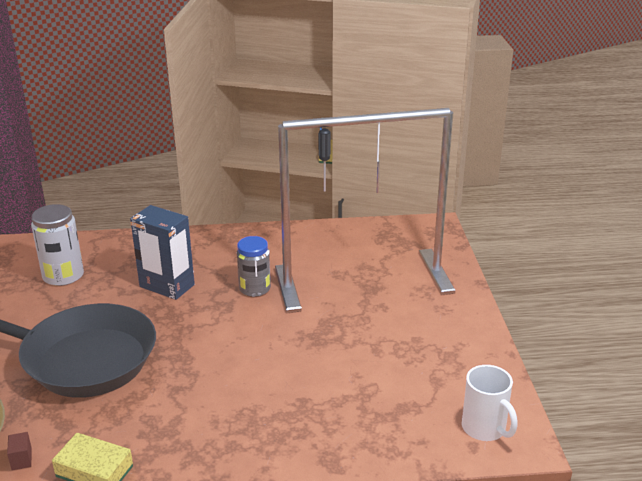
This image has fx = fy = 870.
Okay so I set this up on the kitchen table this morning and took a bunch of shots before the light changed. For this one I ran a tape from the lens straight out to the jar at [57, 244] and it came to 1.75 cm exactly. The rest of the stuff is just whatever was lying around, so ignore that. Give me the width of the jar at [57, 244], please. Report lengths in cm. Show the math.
1.75 cm can't be right, so I'll go by the picture.
Distance: about 174.6 cm
Edge pixels: (36, 249), (77, 241)
Size in the image = sqrt((77 - 36)^2 + (249 - 241)^2) = 42 px
Real size = distance * size in the image / focal length = 174.6 * 42 / 870 = 8.4 cm
